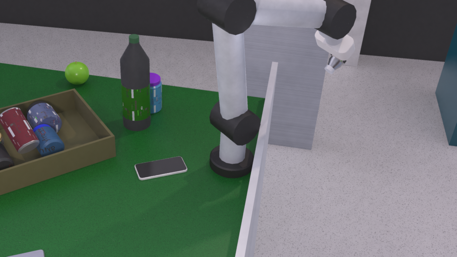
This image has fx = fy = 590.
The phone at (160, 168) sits 1.71 m from the camera.
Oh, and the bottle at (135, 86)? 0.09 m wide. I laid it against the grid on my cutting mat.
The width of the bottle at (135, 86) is 0.09 m.
